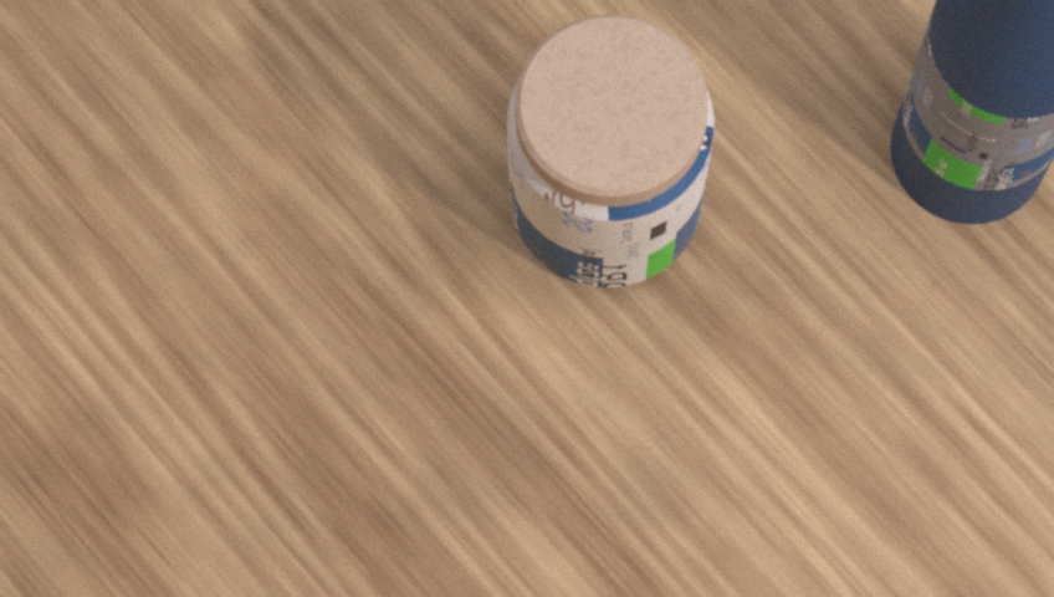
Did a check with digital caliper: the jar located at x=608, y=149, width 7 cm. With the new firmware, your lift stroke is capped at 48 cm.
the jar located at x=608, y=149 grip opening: 7 cm
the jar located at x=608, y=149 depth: 96 cm
